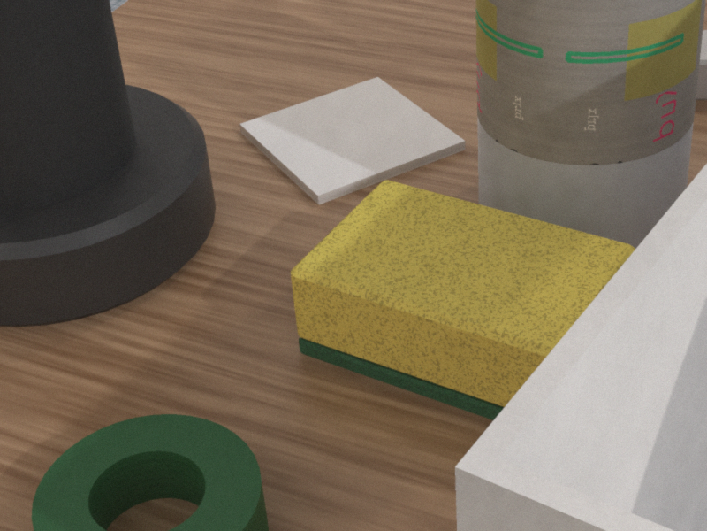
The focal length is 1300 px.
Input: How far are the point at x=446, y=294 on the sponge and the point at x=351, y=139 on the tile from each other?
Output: The distance is about 0.152 meters.
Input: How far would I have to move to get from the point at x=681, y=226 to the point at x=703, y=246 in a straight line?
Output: It comes to 0.019 meters.
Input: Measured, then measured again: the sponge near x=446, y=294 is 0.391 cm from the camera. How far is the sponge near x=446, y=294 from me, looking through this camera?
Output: I think there's been a mix-up: it looks like 0.391 meters, not 0.391 cm.
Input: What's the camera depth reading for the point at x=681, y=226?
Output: I'd estimate 0.264 meters.
